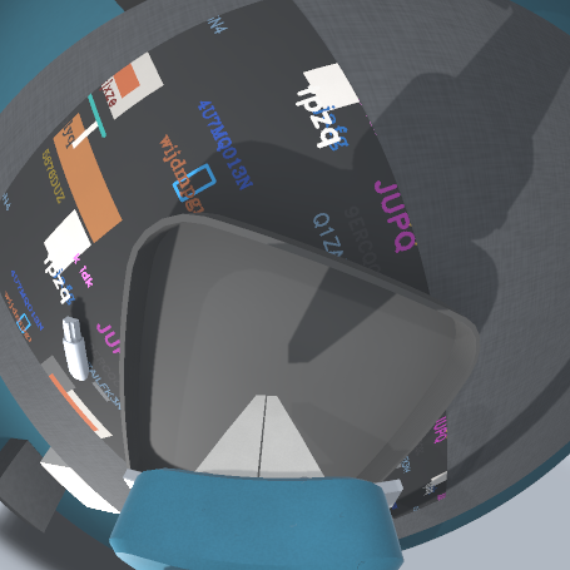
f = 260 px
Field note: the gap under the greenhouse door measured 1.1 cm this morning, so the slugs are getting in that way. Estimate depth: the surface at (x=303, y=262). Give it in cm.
Its depth is about 13.9 cm.
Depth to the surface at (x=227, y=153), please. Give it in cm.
Around 12.4 cm.
